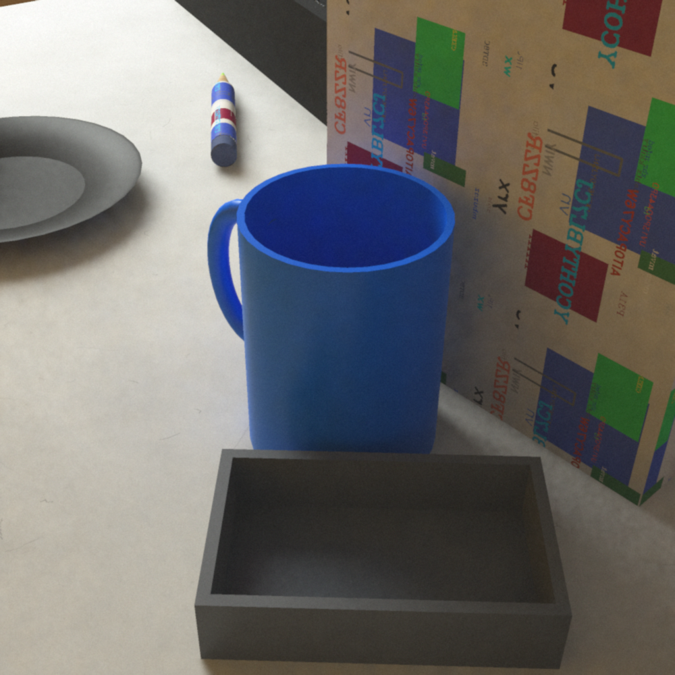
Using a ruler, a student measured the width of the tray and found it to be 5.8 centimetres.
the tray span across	5.8 centimetres.
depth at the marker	47.4 centimetres.
